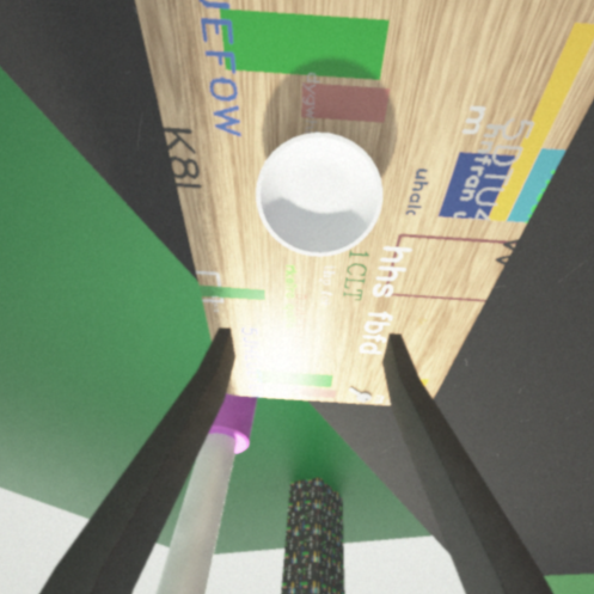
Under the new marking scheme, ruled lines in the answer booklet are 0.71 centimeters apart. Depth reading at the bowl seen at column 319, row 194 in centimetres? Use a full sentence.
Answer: The camera is separated from the bowl seen at column 319, row 194 by 26.1 centimeters.
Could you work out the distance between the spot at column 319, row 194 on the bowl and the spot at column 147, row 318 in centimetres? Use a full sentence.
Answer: From the spot at column 319, row 194 on the bowl to the spot at column 147, row 318 it is 157 centimeters.
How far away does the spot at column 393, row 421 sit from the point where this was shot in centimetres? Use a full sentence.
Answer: Measured from the camera, the spot at column 393, row 421 is 47.6 centimeters away.
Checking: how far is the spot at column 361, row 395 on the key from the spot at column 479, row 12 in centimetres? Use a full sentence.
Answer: The vector from the spot at column 361, row 395 on the key to the spot at column 479, row 12 has a length of 38.8 centimeters.
